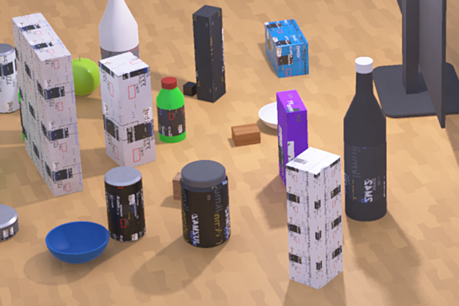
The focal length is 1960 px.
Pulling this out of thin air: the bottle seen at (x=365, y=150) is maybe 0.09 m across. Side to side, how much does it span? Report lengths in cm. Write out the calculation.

Distance from the camera: about 345.2 cm
Edges: (343, 139), (386, 139)
Apparent size = 386 - 343 = 43 px
Real size = distance from the camera * apparent size / focal length = 345.2 * 43 / 1960 = 7.6 cm
